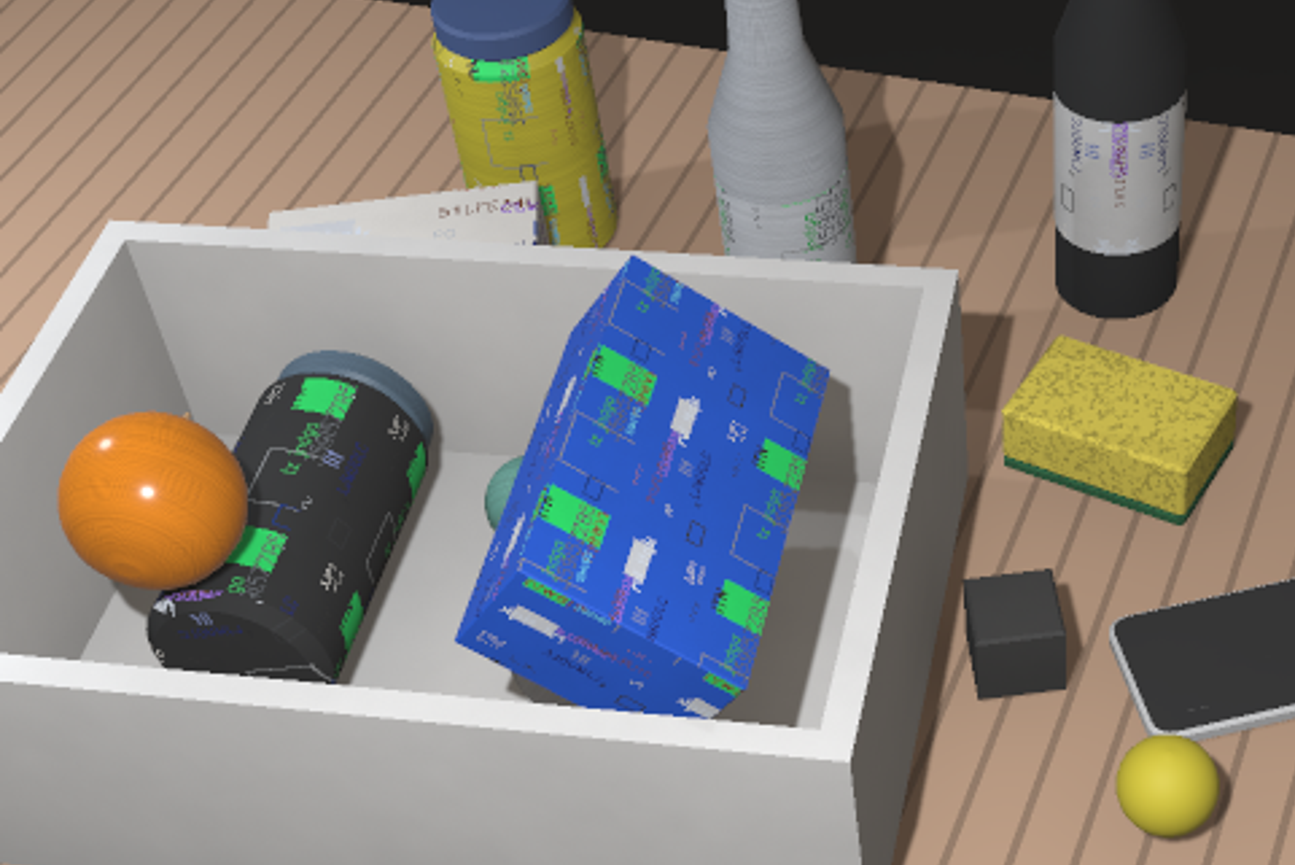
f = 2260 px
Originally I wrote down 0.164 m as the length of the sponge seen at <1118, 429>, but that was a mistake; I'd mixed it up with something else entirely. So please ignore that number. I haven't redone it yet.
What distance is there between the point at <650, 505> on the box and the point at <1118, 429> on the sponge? Approx. 0.245 m
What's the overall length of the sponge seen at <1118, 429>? Approx. 0.096 m
